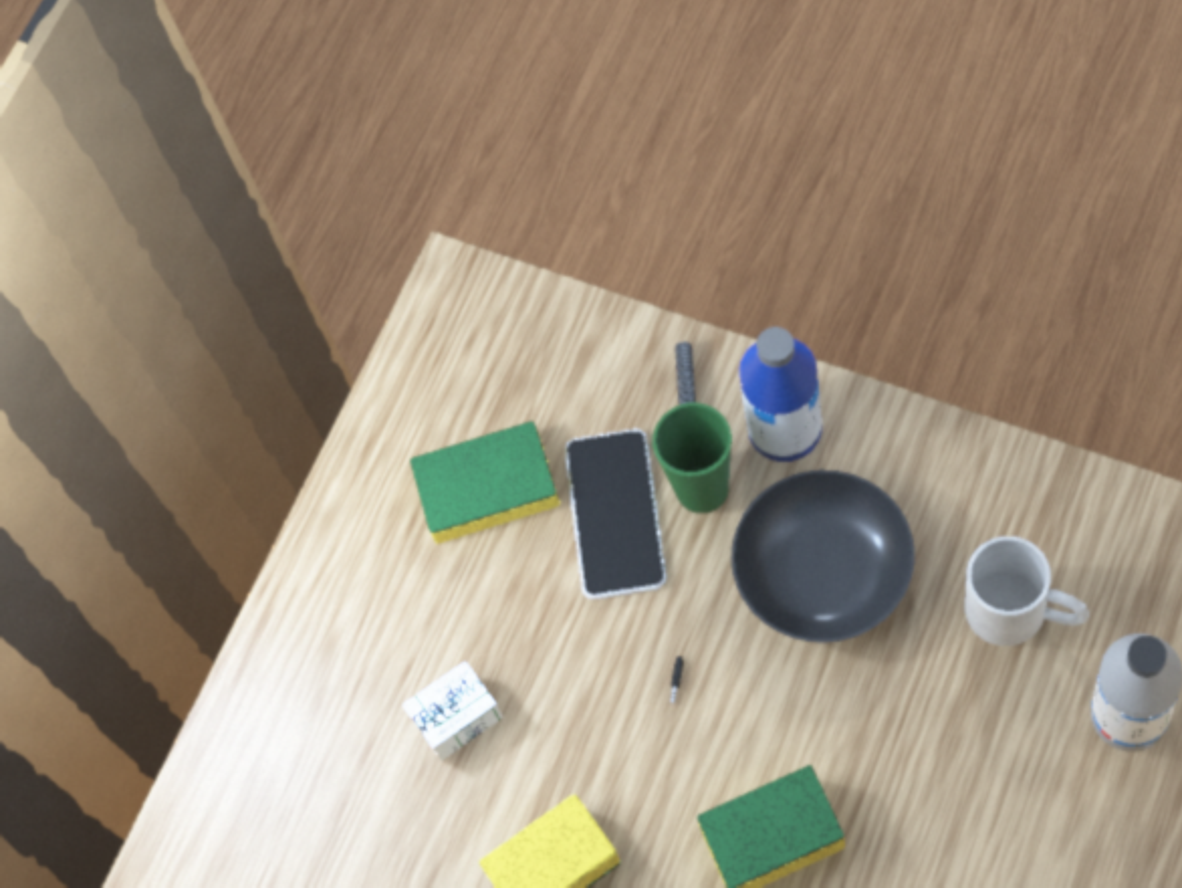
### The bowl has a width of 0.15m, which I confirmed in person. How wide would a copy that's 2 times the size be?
That would be 0.3m.

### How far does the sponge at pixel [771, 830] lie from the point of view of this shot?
That's 1.94m.

